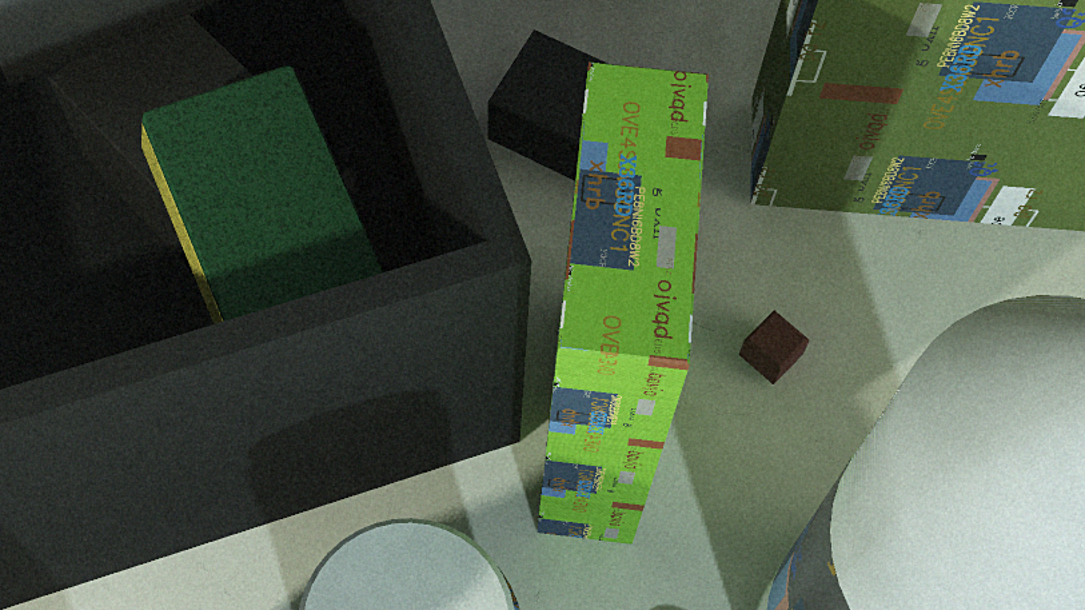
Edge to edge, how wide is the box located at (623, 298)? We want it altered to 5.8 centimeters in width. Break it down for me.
Distance ≈ 44.5 cm
Edge pixels: (562, 297), (692, 311)
Size in the image = sqrt((692 - 562)^2 + (311 - 297)^2) = 131 px
Focal length ≈ 1590 px
True size = distance * size in the image / focal length = 44.5 * 131 / 1590 = 3.7 cm
